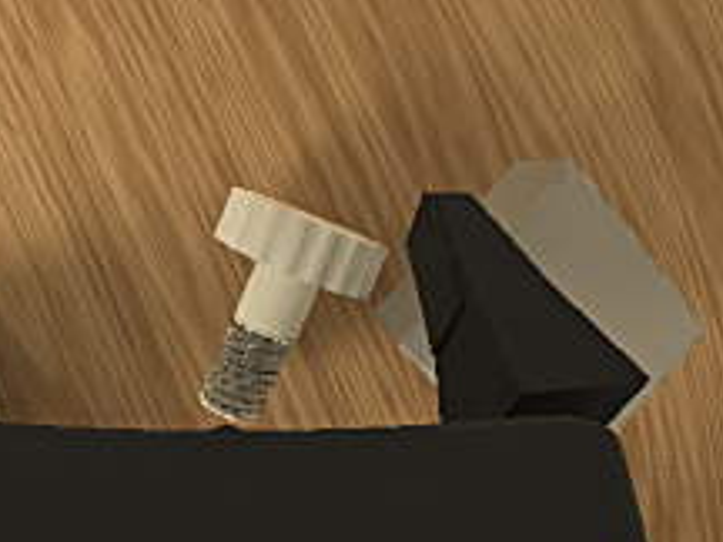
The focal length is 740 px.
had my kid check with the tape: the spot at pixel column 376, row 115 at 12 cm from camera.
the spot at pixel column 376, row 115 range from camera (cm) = 12
